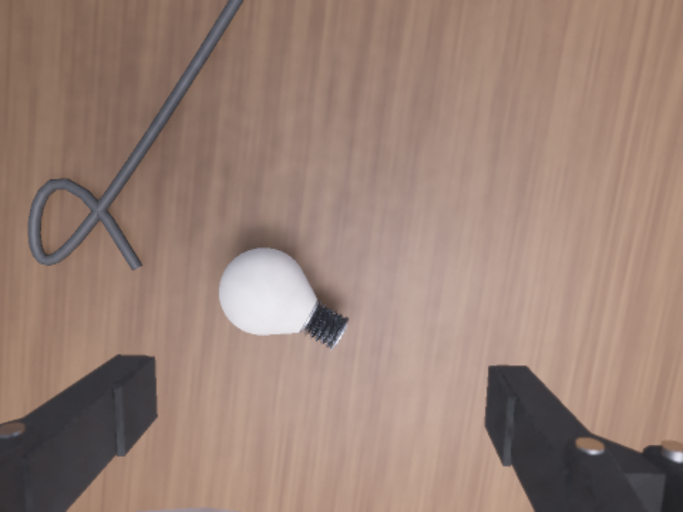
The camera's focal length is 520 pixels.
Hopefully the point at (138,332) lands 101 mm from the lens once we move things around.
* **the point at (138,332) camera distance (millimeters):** 255
